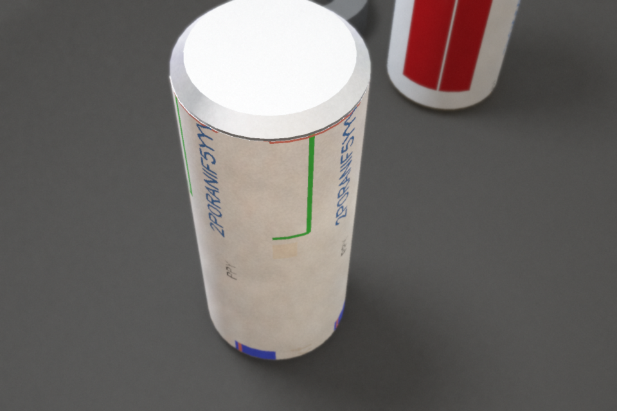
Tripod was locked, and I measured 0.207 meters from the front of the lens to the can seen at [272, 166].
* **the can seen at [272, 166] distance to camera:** 0.207 meters.
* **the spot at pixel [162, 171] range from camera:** 0.357 meters.
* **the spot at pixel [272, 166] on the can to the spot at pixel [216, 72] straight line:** 0.028 meters.
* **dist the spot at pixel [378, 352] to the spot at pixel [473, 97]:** 0.134 meters.
